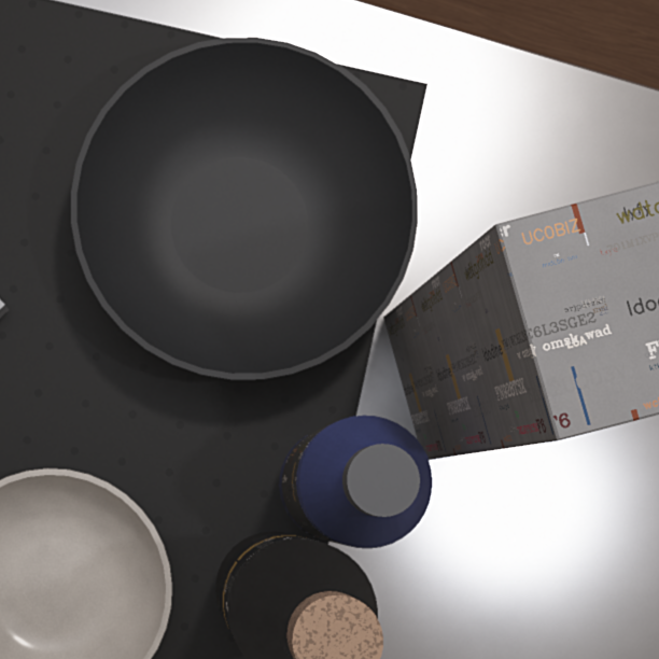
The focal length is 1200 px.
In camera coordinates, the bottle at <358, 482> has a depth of 493 mm.
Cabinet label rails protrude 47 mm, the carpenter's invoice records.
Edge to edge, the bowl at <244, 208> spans 172 mm.
